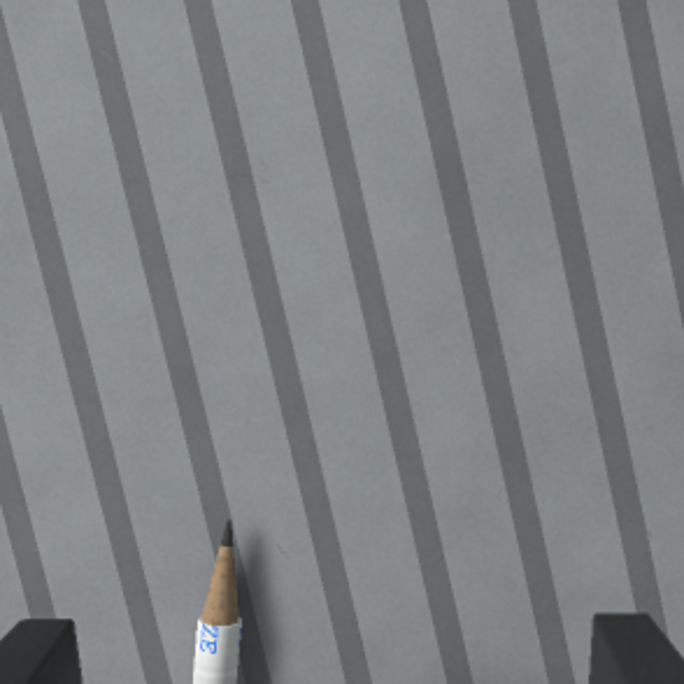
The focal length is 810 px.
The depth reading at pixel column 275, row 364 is 0.198 m.
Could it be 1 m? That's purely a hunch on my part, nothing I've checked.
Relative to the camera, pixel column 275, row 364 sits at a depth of 0.198 m.
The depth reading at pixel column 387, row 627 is 0.195 m.
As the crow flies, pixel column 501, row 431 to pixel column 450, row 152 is 0.067 m.
